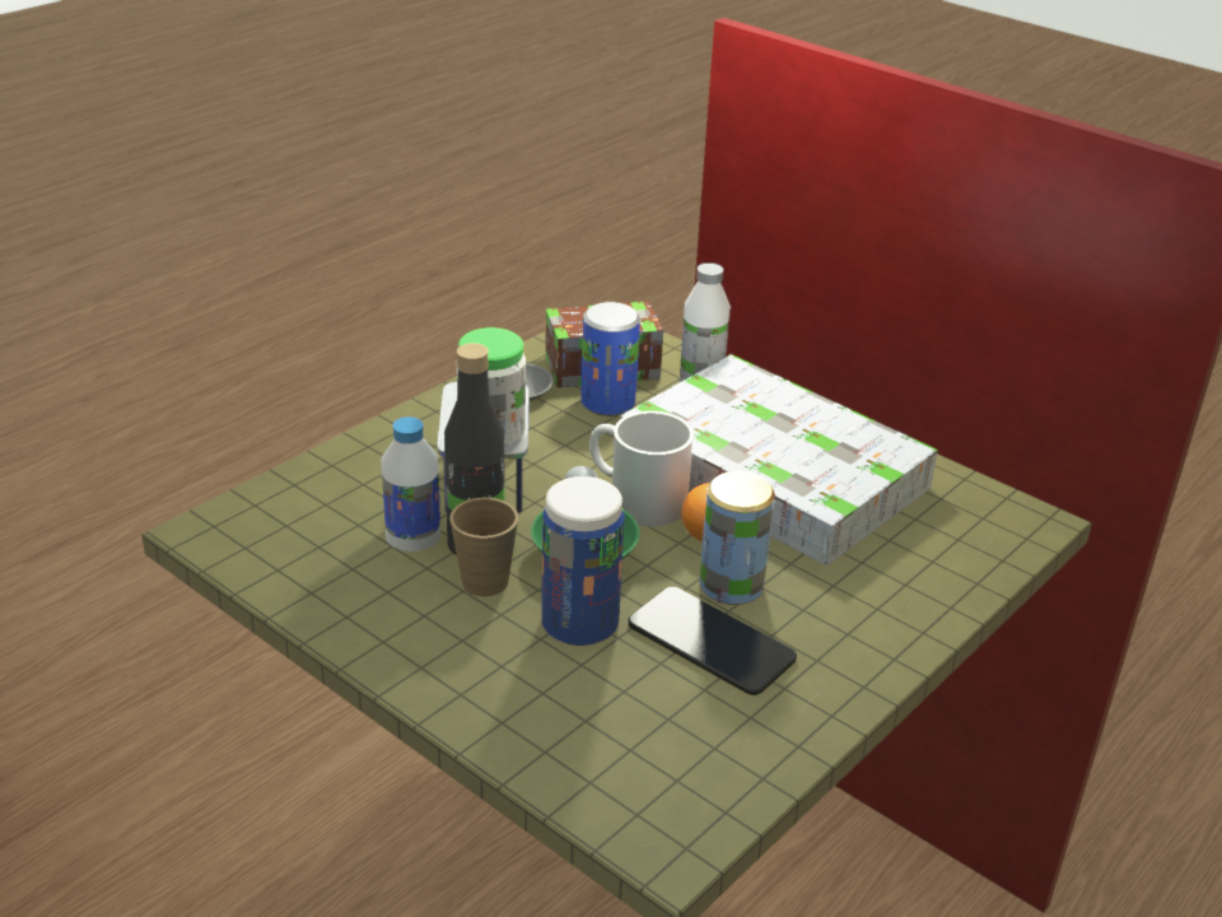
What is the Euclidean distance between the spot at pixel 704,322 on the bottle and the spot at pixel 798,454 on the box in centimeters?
23
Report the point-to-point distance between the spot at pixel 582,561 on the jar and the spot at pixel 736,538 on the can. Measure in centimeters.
17
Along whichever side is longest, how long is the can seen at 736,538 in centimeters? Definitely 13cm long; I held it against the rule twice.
13
